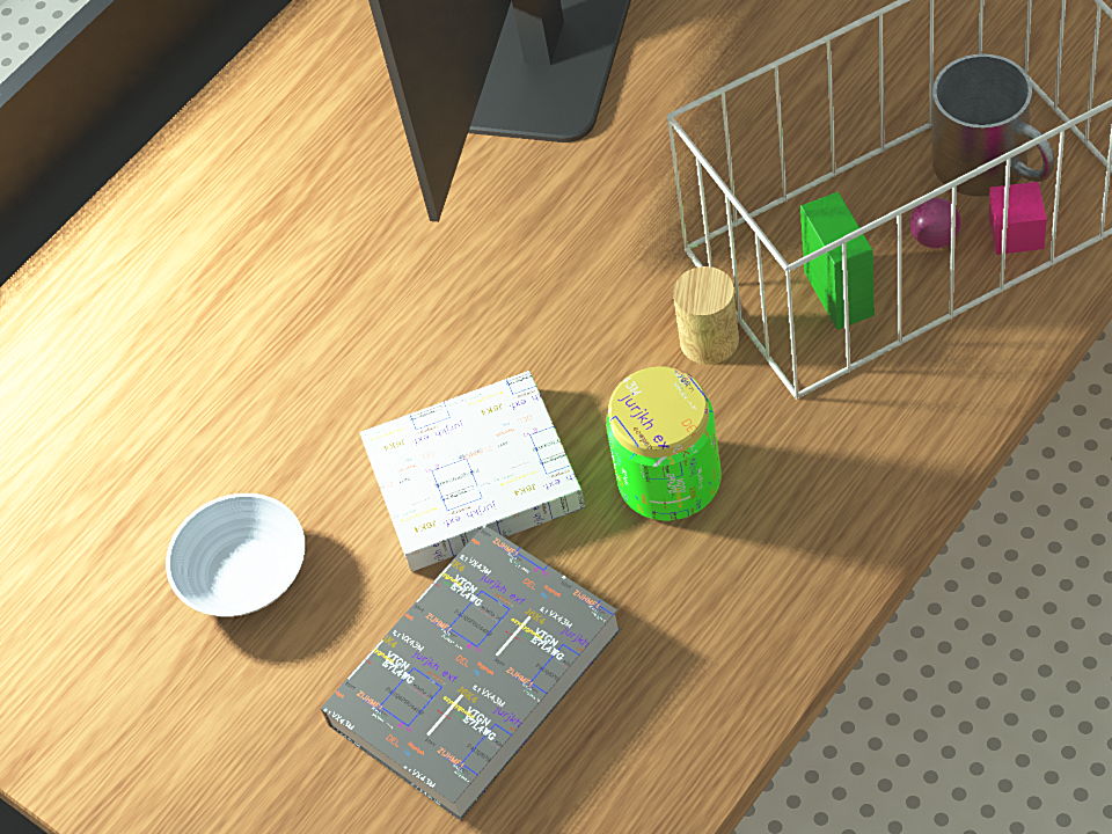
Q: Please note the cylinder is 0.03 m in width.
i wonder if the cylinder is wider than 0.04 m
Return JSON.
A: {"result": false}
